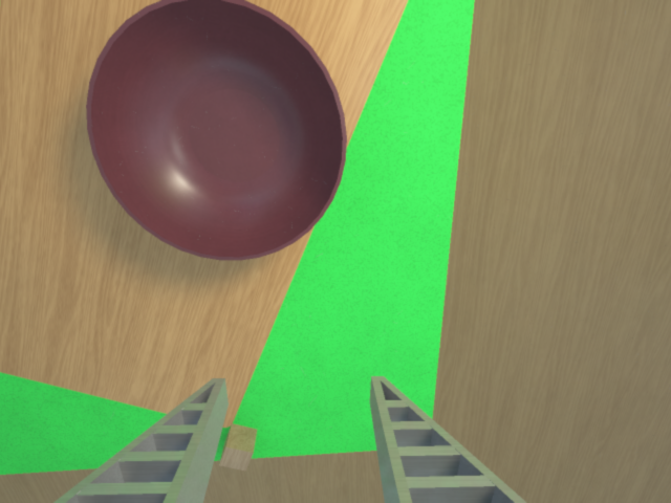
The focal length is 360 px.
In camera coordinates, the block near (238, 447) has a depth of 395 mm.
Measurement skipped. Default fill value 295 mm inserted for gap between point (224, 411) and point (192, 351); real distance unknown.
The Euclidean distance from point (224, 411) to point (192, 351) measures 299 mm.
